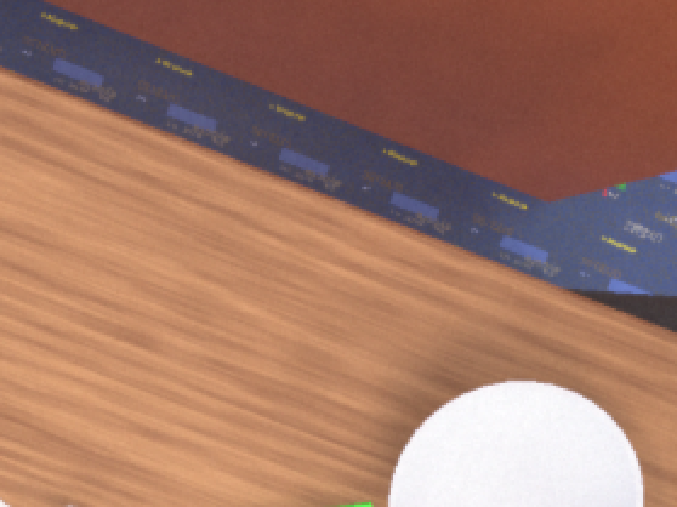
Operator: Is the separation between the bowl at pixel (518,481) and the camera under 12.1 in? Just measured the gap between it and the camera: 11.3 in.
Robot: yep
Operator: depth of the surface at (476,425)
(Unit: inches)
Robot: 11.2 in
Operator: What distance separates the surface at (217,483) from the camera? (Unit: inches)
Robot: 11 in
